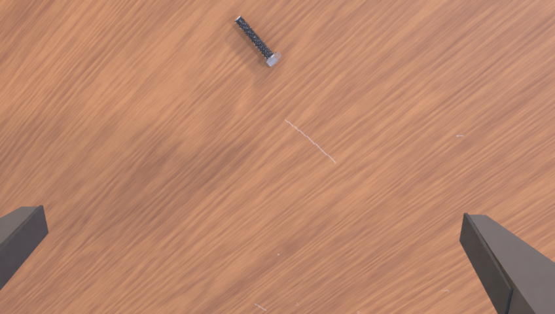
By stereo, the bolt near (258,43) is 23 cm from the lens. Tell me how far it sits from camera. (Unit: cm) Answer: 23 cm
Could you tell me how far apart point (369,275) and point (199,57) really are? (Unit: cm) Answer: about 15 cm
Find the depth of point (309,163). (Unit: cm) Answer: about 26 cm
